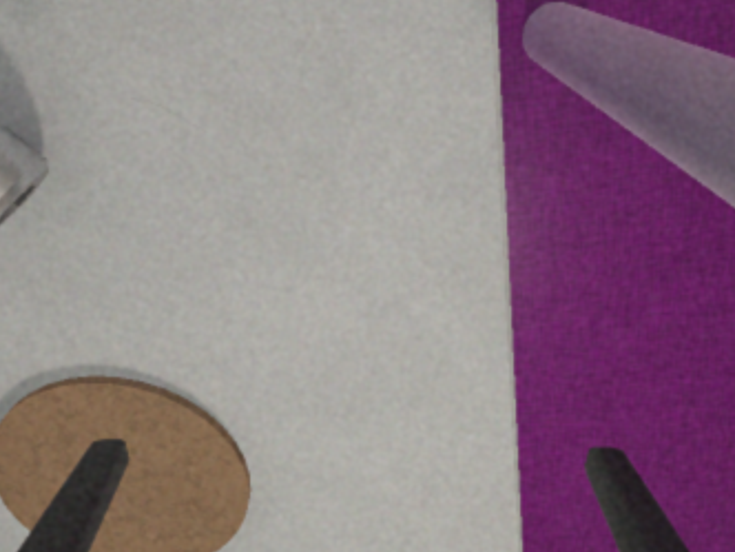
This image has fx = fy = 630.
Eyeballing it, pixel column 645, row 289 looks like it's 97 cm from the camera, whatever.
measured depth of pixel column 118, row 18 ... 15.9 cm
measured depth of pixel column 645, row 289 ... 116.9 cm
